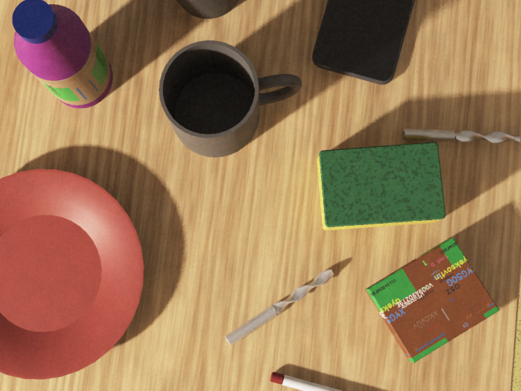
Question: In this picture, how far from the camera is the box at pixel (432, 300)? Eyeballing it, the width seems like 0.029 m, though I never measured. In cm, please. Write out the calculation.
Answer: Real span ≈ 8.4 cm
Edges: (388, 326), (475, 273)
Span in the image = √((475 − 388)² + (326 − 273)²) = 102 px
Focal length ≈ 940 px
Depth = focal length × real span ÷ span in the image = 940 × 8.4 ÷ 102 = 77.4 cm
